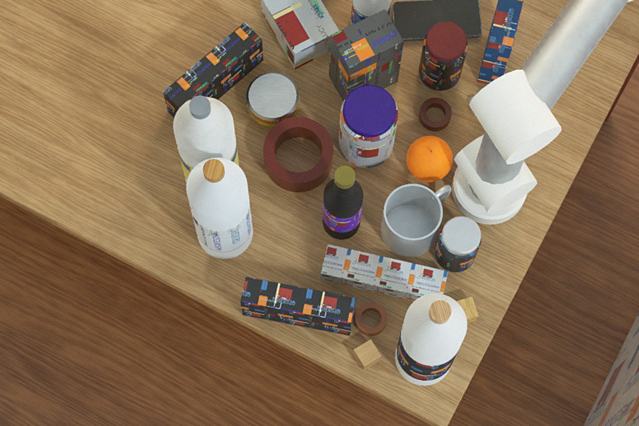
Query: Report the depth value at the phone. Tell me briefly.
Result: The camera is separated from the phone by 250 cm.
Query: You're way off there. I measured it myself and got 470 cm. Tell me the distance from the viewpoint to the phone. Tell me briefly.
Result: The phone has a depth from the camera of 470 cm.
